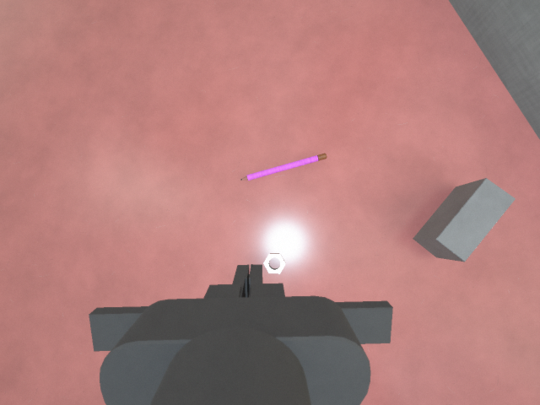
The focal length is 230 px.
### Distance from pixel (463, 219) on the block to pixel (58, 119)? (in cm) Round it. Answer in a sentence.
That's roughly 61 centimetres.

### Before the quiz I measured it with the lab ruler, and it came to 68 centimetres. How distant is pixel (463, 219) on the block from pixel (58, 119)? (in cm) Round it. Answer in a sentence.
The answer is 68 centimetres.

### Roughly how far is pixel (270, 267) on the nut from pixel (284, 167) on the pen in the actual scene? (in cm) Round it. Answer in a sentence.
It comes to 16 centimetres.

